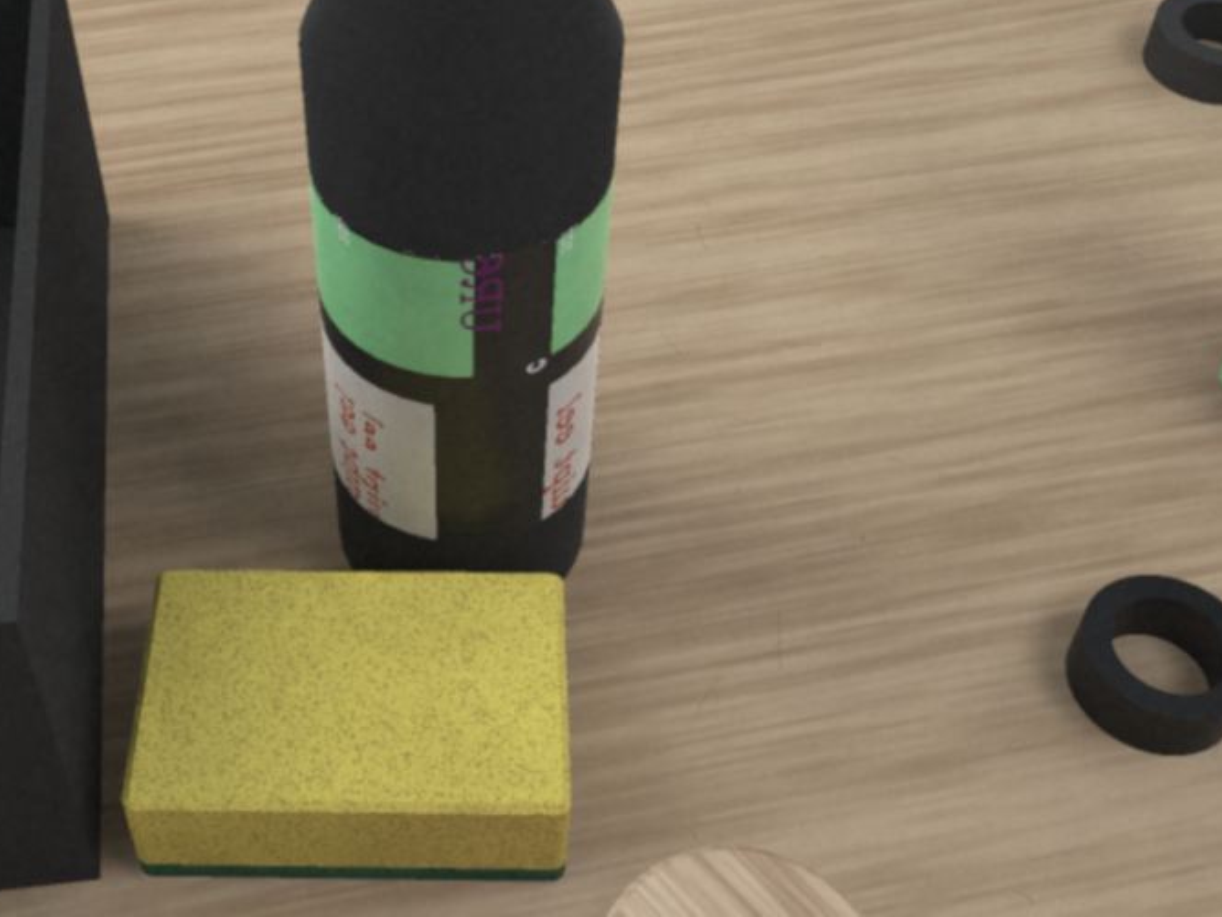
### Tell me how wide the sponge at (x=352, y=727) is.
111 mm

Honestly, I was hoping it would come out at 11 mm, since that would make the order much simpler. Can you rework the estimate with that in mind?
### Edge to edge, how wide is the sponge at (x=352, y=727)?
111 mm

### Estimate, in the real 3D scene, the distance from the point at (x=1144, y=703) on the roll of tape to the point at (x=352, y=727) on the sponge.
215 mm

